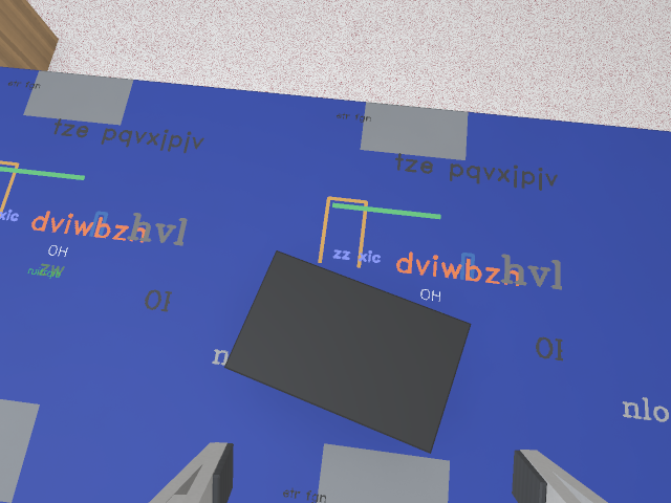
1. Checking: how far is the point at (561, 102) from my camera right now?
Close to 134.7 centimeters.
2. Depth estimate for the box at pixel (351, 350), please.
I'd estimate 22.2 centimeters.
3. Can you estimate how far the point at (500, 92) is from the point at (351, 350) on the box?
Looks like 133.6 centimeters.
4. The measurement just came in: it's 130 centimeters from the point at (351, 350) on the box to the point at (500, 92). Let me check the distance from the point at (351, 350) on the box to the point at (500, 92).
I get 130 centimeters.
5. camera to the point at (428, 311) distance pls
22 centimeters.
